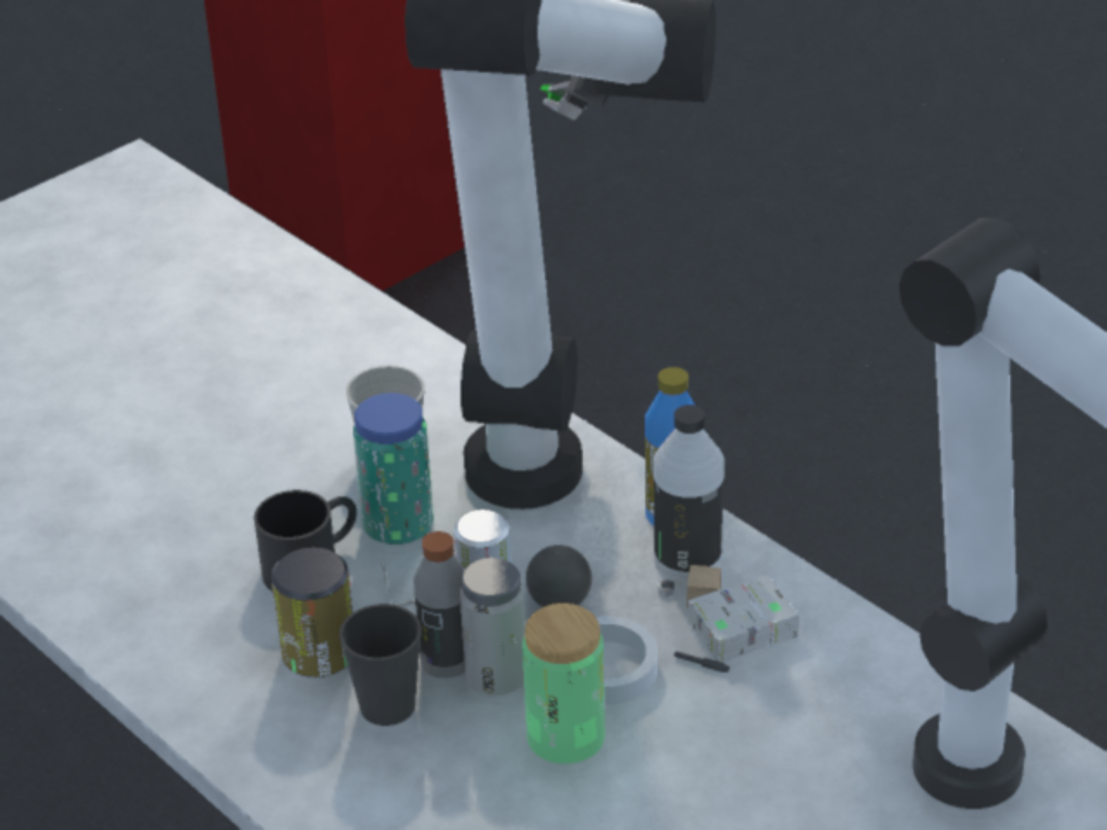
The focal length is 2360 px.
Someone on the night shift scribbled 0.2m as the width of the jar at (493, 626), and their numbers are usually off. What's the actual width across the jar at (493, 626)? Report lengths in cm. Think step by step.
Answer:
Depth ~ 221.8 cm
Opposite edges: (462, 626), (524, 626)
Size in pixels = 524 - 462 = 62 px
True size = depth * size in pixels / focal length = 221.8 * 62 / 2360 = 5.8 cm
